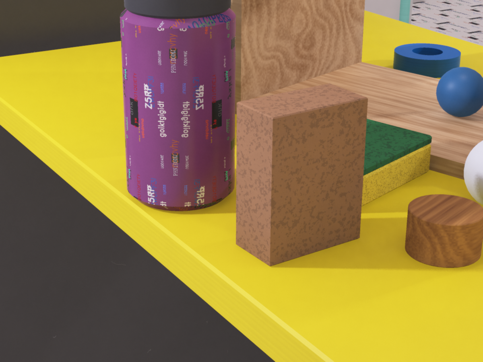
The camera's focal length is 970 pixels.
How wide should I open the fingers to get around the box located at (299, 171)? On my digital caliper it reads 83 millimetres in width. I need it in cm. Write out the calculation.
Real size = 8.3 cm (your figure)
So the width is 8.3 cm.
